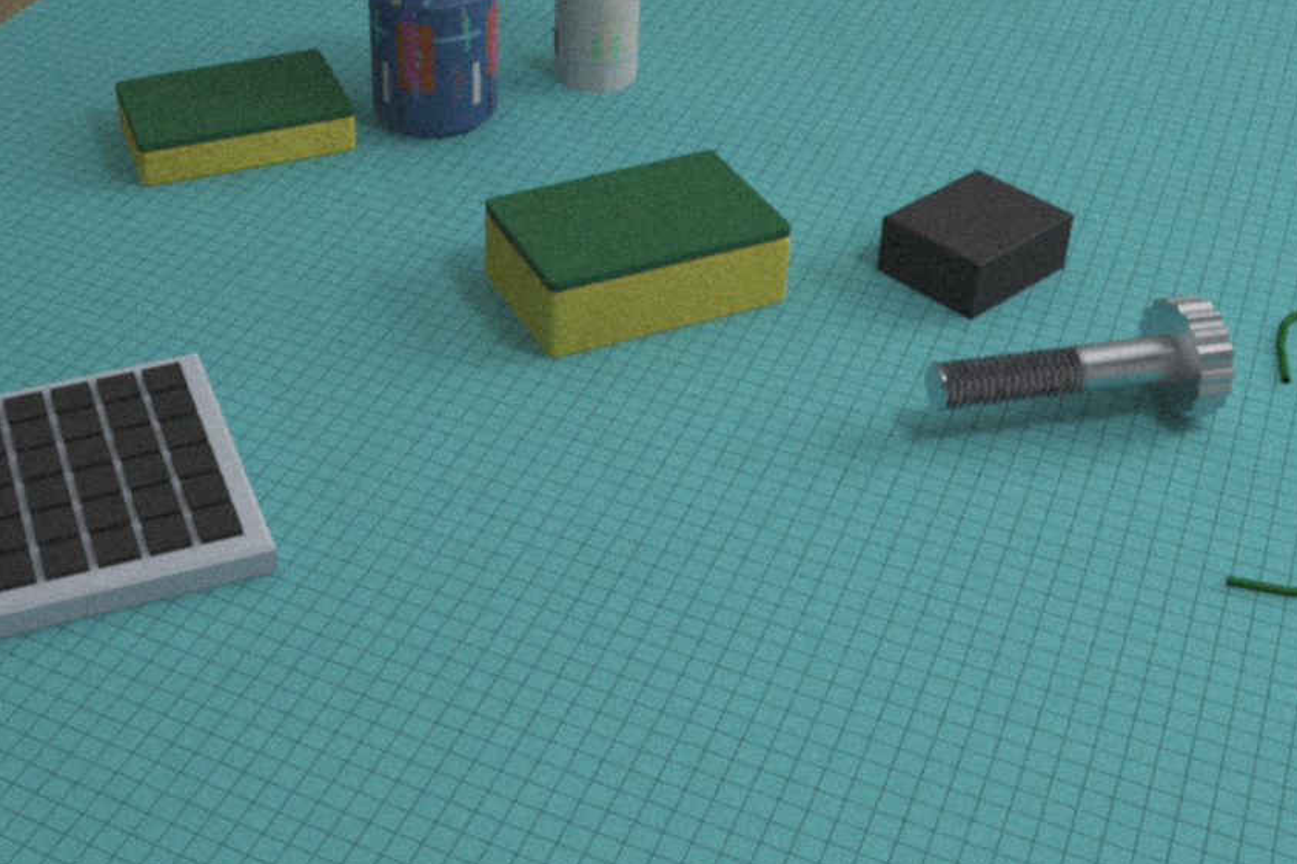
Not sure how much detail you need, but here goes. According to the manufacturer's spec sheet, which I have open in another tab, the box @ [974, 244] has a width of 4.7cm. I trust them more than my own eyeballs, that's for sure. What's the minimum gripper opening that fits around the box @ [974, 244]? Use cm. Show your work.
Actual size = 4.7 cm (your figure)
Answer: 4.7 cm
